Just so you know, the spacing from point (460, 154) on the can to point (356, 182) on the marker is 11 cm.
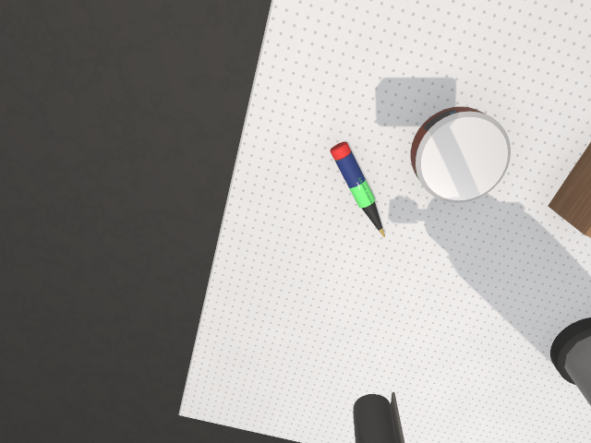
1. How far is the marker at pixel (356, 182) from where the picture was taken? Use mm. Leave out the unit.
456
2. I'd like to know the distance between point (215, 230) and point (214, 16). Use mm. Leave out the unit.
749
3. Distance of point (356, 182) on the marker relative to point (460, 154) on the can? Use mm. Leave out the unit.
110
